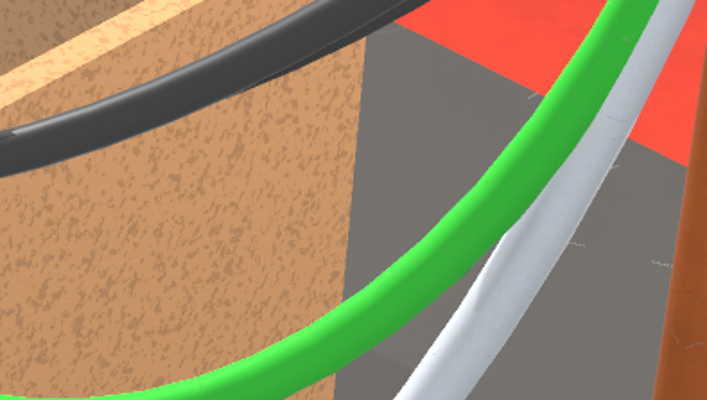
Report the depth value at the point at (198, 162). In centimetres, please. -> 90.3 centimeters
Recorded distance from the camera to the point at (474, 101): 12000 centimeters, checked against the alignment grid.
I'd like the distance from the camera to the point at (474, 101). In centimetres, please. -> That 12000 centimeters doesn't fit this picture. I'd estimate 128.5 centimeters.
